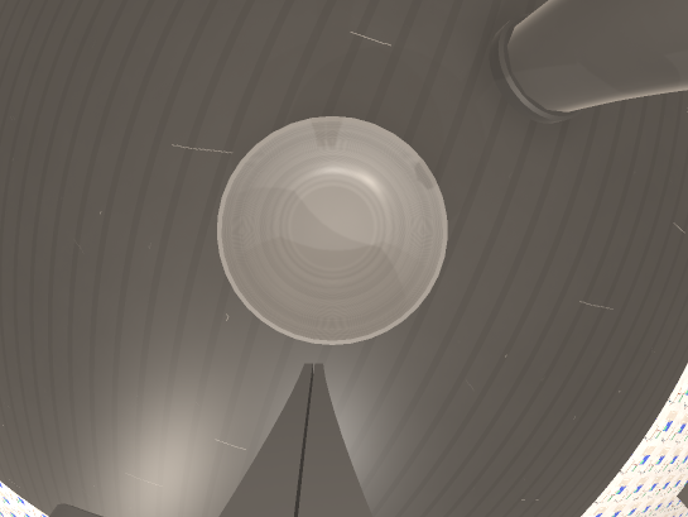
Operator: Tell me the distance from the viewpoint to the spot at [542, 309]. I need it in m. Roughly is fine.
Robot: ~0.27 meters
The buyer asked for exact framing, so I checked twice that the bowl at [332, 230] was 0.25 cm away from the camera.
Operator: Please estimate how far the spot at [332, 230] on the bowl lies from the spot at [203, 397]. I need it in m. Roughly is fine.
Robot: ~0.19 meters
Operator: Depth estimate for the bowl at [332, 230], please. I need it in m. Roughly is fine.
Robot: It looks closer to 0.25 meters, so I'd double-check that 0.25 cm.
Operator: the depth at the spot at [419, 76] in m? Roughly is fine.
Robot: ~0.23 meters
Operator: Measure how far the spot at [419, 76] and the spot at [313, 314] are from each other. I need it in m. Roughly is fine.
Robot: ~0.19 meters
